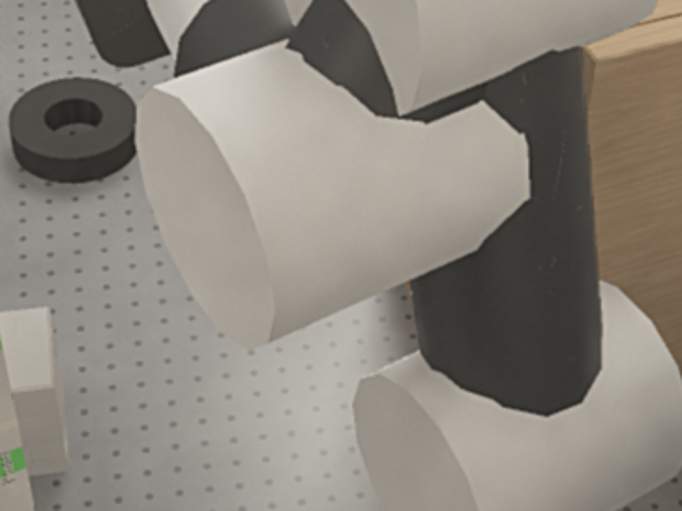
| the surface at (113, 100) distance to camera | 96.3cm |
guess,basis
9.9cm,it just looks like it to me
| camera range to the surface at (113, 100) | 96.3cm |
